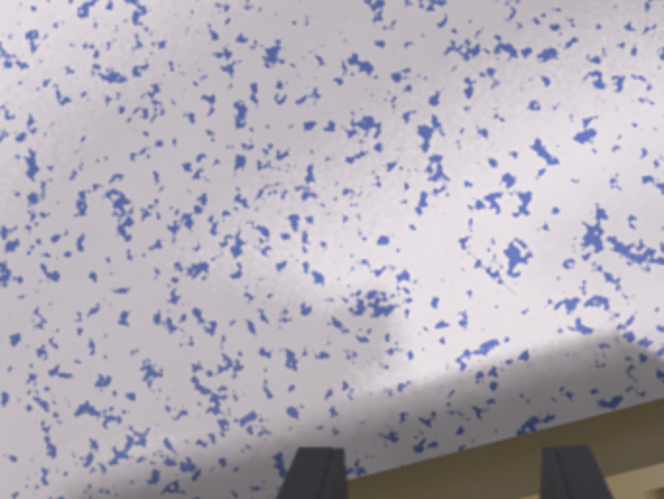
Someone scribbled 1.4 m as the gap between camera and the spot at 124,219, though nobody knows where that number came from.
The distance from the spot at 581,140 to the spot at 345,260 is 0.086 m.
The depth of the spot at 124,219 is 0.229 m.
